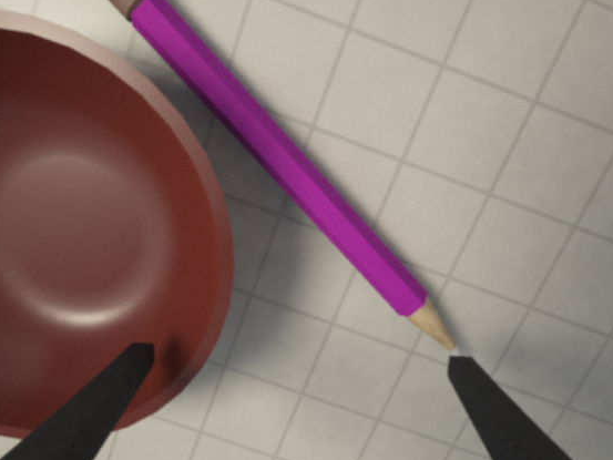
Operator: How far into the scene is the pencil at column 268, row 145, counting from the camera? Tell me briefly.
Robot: 100 millimeters.
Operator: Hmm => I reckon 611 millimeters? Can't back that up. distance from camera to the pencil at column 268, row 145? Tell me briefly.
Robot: Looks like 100 millimeters.
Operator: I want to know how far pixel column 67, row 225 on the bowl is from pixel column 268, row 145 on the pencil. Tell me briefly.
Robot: About 56 millimeters, straight-line.
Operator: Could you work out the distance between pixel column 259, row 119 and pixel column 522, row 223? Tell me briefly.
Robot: Somewhere around 70 millimeters.
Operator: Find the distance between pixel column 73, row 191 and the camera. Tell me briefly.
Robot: Pixel column 73, row 191 sits about 108 millimeters away.
